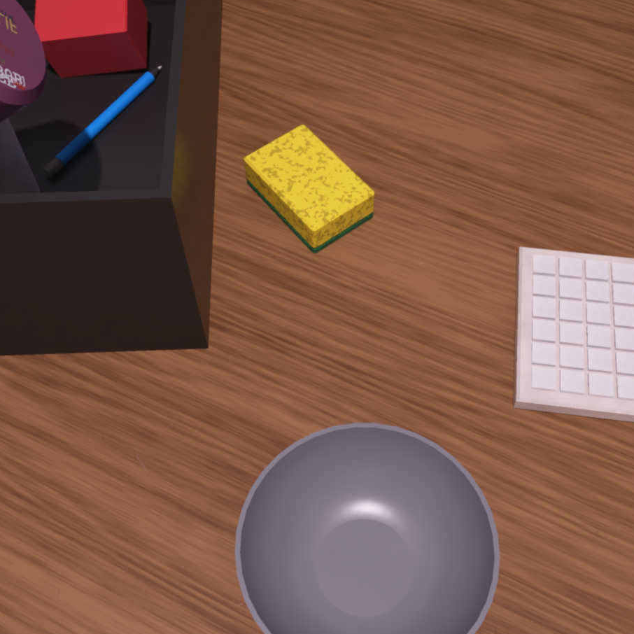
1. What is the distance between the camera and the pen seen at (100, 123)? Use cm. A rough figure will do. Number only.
73
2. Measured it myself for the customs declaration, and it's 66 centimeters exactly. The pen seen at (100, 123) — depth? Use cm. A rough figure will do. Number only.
66
